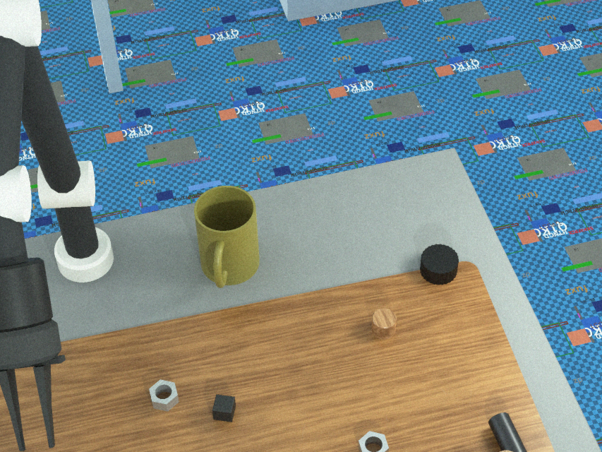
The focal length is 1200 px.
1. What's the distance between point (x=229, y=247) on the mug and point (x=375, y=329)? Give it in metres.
Roughly 0.21 meters.
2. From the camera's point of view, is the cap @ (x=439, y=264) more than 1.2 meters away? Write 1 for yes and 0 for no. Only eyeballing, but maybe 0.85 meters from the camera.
1
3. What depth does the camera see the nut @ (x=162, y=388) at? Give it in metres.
1.49 meters or so.
